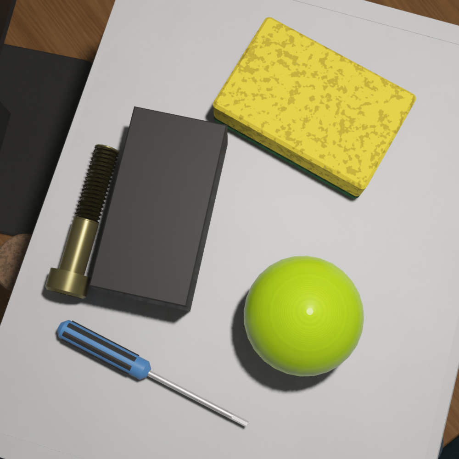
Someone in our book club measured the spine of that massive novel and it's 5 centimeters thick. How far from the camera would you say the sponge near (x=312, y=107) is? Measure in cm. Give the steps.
Physical span: about 7.2 cm
Edge pixels: (282, 158), (340, 54)
Apparent span = sqrt((340 - 282)^2 + (158 - 54)^2) = 119 px
Focal length: about 690 px
Distance from the camera = focal length * physical span / apparent span = 690 * 7.2 / 119 = 41.7 cm
